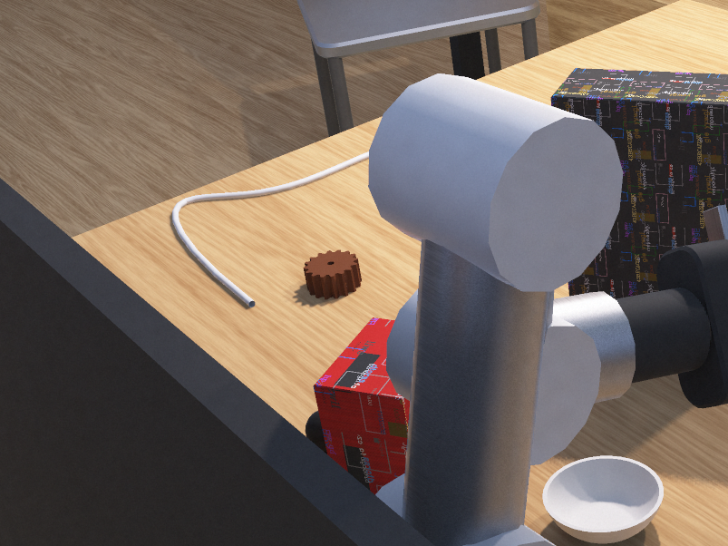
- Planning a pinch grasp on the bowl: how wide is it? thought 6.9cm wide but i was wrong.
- ~8.1cm
